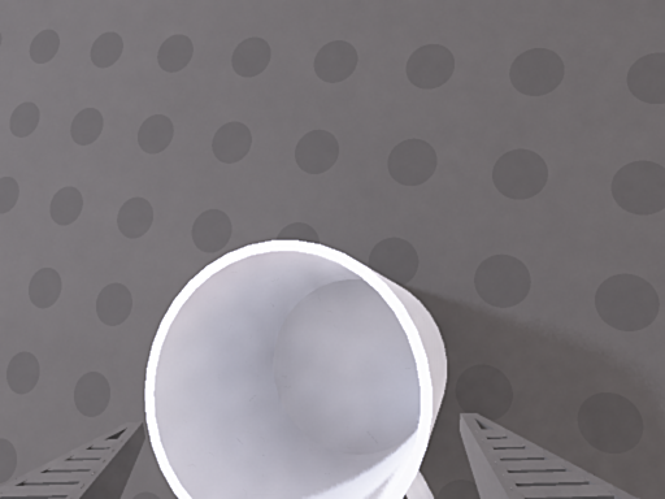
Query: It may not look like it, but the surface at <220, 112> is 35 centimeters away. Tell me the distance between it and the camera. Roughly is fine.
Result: 35 centimeters.
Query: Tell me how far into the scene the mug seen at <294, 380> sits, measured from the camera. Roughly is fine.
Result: Roughly 30 centimeters.
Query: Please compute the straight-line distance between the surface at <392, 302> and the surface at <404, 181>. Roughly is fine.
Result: Roughly 15 centimeters.
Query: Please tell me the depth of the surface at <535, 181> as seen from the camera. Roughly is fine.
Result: Roughly 28 centimeters.
